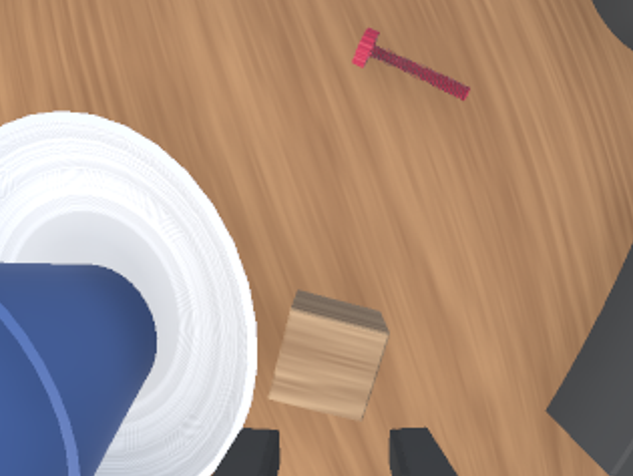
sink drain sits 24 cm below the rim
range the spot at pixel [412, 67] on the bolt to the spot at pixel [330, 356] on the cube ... 10 cm
